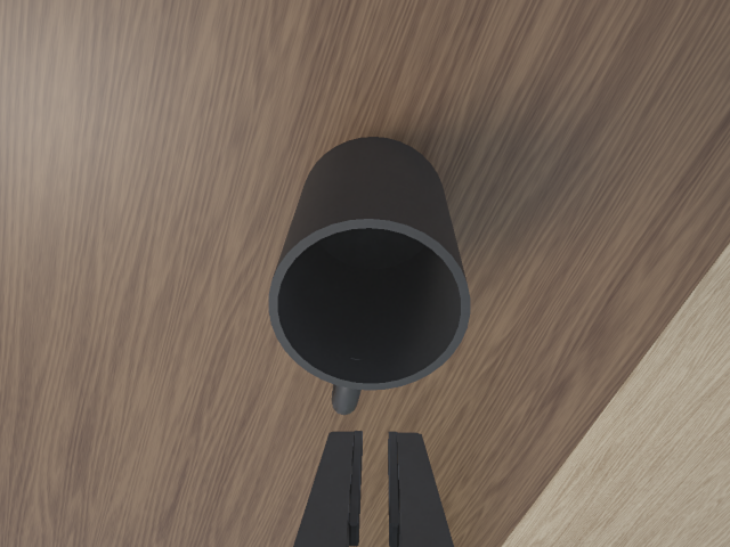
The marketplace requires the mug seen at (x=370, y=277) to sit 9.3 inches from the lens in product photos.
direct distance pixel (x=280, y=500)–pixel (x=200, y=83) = 9.8 inches
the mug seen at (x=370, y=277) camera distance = 10.6 inches
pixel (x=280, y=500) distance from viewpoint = 14.2 inches
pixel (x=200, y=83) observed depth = 9.5 inches
